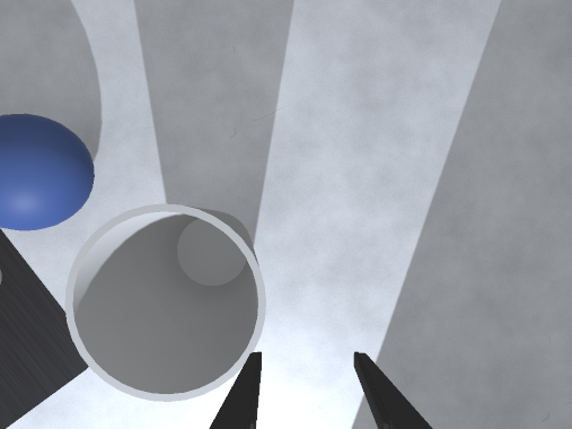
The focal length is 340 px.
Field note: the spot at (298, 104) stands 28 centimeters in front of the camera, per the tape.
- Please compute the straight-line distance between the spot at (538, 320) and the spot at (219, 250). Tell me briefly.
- Straight line: 27.9 centimeters.
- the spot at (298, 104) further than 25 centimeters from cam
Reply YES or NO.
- YES
